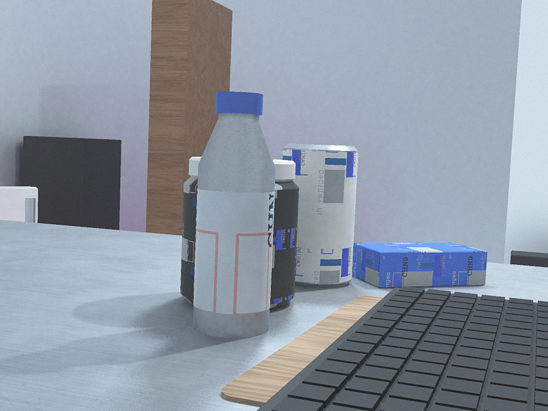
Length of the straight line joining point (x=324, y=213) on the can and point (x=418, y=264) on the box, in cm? Somewhere around 10.2 centimetres.
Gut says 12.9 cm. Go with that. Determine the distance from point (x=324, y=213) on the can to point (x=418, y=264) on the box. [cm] Close to 10.2 centimetres.
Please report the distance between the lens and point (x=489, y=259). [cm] 579.6 centimetres.
